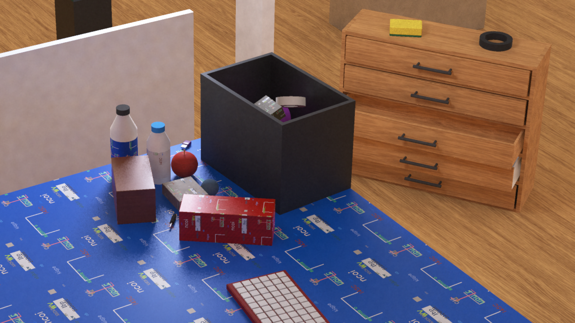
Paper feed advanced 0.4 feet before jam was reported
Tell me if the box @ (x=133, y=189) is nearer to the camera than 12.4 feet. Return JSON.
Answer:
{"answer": true}
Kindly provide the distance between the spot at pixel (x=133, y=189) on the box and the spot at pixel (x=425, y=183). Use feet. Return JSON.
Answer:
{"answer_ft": 6.8}
